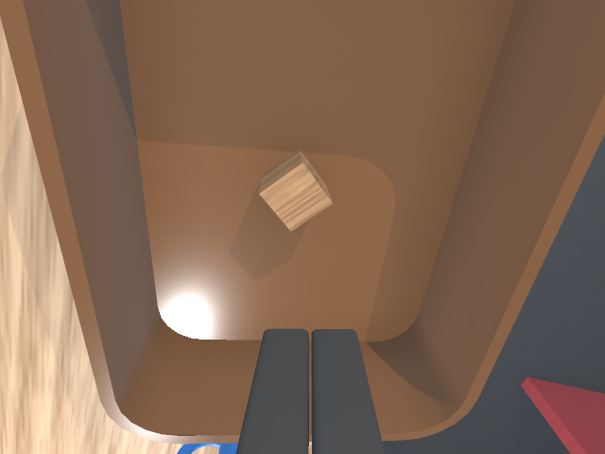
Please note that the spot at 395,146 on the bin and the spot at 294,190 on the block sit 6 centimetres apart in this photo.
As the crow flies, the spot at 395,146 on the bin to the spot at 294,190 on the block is 6 centimetres.
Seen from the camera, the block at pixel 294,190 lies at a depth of 16 centimetres.
